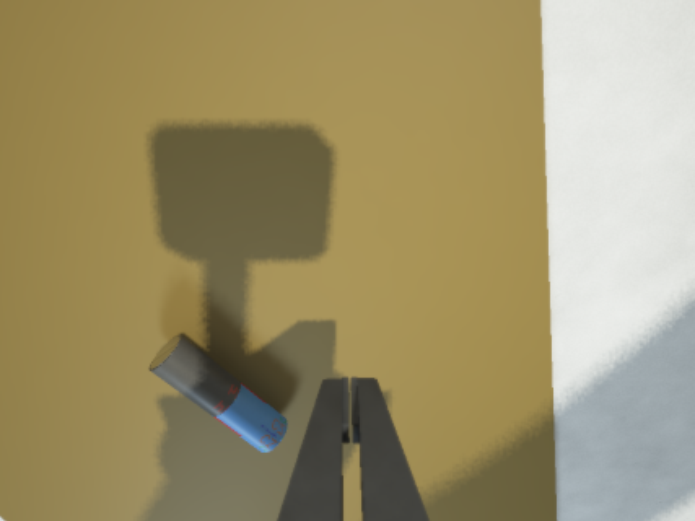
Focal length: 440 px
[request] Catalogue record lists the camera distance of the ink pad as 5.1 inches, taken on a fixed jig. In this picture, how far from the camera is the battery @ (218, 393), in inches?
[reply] 7.1
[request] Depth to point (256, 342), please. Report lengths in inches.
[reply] 7.4
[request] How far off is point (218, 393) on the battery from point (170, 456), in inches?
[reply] 3
